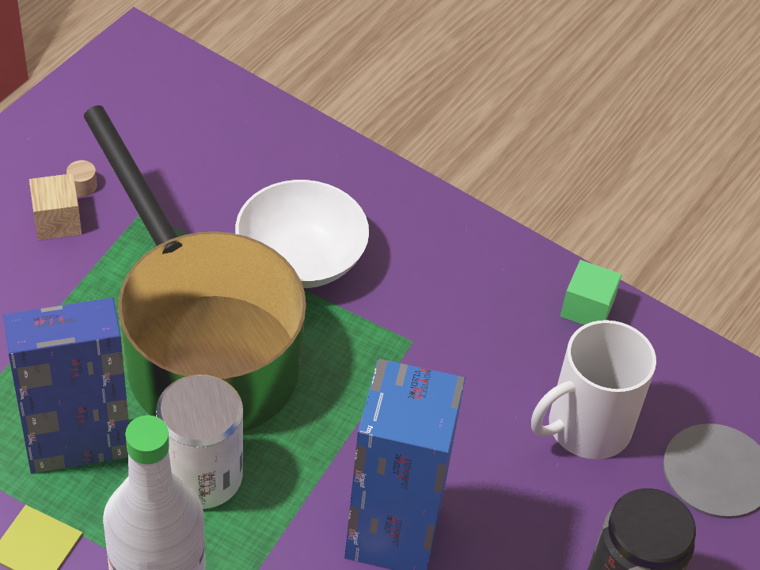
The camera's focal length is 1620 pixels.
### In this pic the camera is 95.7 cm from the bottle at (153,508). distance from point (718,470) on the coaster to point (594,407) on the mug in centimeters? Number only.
11.9

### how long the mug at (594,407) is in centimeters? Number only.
10.4

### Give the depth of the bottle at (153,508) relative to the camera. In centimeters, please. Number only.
95.7

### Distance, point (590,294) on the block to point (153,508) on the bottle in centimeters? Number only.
45.5

